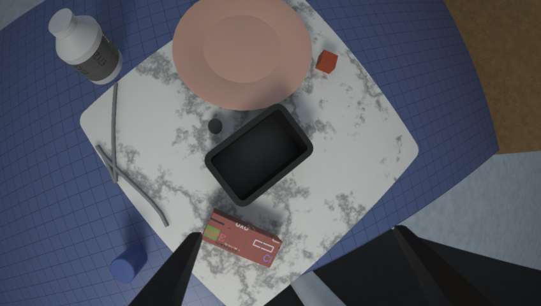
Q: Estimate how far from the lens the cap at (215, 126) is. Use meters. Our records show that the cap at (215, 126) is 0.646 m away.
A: 0.646 m.
